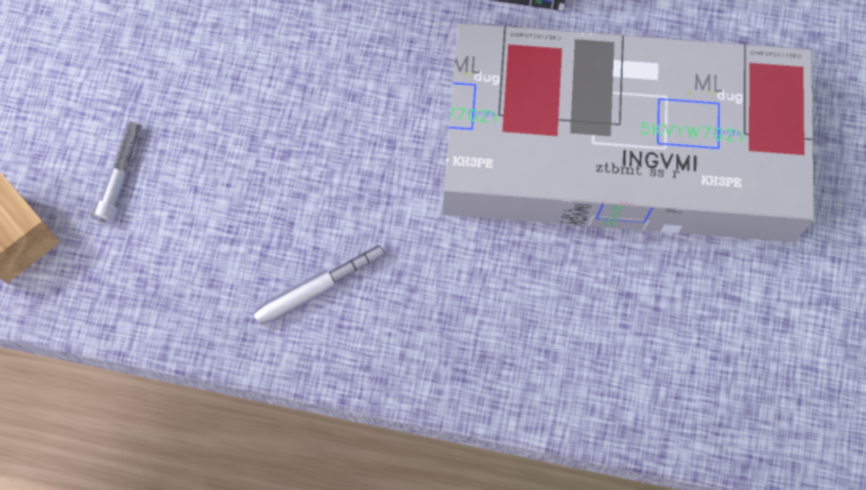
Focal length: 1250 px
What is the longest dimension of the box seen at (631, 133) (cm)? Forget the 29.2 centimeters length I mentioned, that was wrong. ~17.9 centimeters
